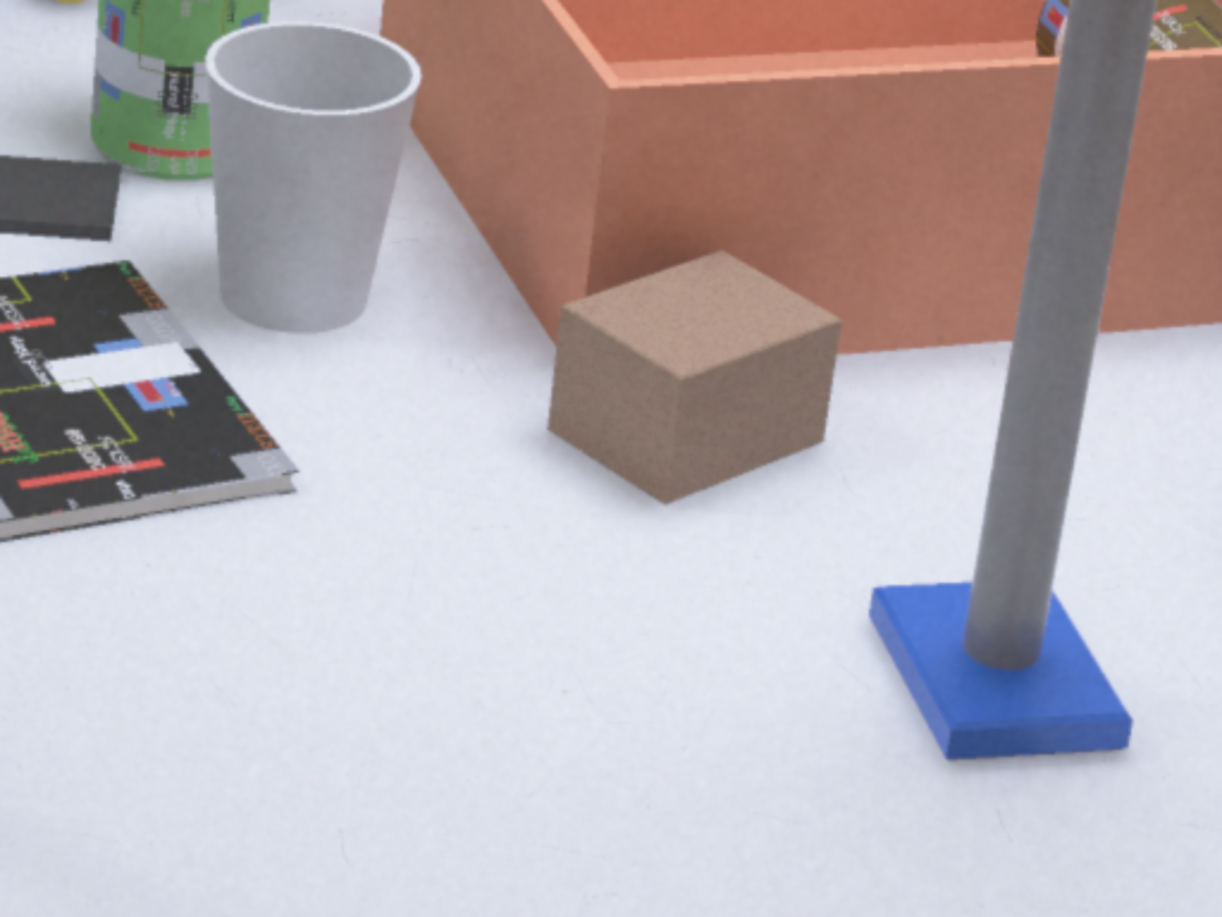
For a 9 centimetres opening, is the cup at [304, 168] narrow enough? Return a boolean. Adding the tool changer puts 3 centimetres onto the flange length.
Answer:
true
